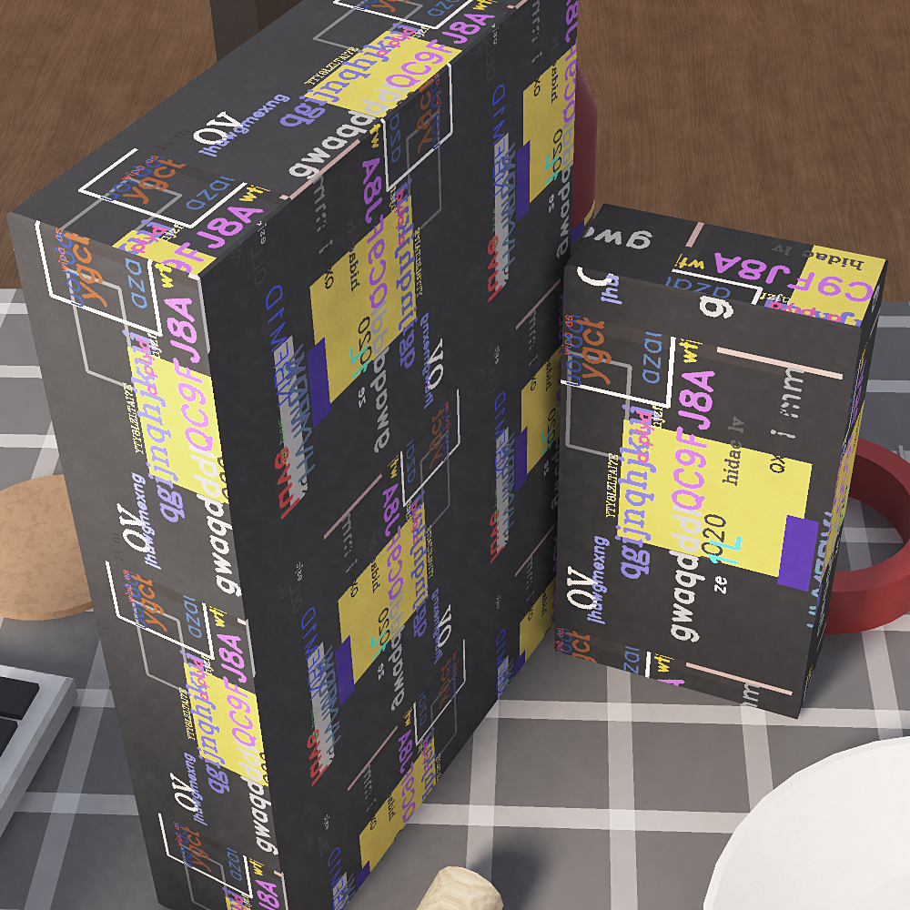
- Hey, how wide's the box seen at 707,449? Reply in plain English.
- Roughly 10.2 cm.
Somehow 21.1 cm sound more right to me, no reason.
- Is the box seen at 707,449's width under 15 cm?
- Yes
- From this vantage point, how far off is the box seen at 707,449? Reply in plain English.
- 59.5 cm.
